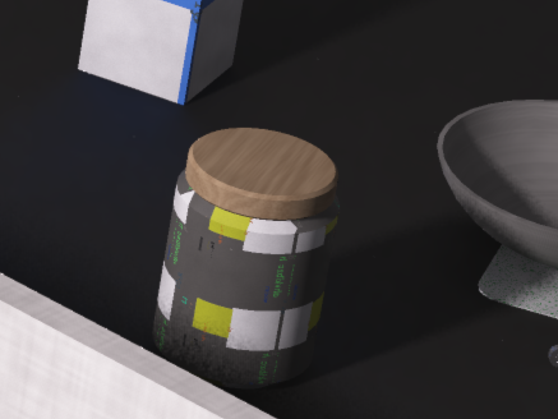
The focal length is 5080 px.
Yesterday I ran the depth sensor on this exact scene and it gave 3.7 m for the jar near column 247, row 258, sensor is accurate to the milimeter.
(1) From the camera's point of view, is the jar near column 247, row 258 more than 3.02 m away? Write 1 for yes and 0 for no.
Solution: 1
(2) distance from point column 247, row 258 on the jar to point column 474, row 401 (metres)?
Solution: 0.22
